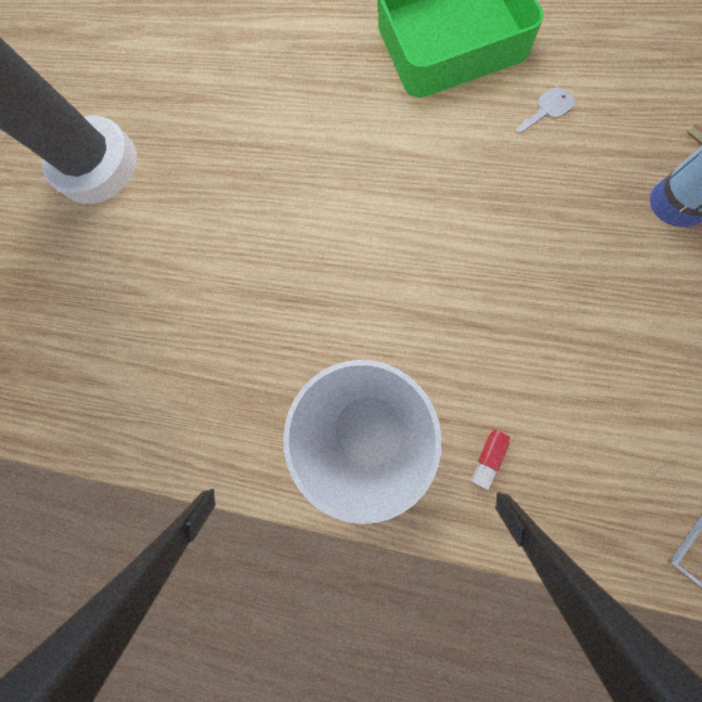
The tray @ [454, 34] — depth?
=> Around 0.33 metres
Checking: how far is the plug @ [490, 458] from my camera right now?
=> Around 0.24 metres
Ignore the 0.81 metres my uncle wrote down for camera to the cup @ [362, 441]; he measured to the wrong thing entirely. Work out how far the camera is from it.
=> Around 0.26 metres
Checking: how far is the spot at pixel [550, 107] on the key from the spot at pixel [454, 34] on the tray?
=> Around 0.13 metres
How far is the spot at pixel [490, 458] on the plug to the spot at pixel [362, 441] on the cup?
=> Around 0.1 metres
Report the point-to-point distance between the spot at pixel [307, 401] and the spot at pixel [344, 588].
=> Around 1.14 metres
